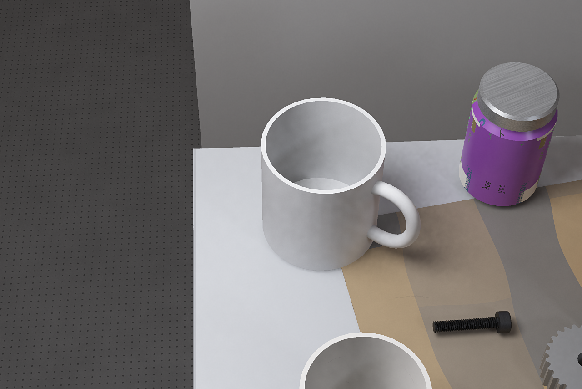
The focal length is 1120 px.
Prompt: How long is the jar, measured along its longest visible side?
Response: About 0.11 metres.

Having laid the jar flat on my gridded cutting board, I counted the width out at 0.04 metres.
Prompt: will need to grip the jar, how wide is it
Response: 0.04 metres.

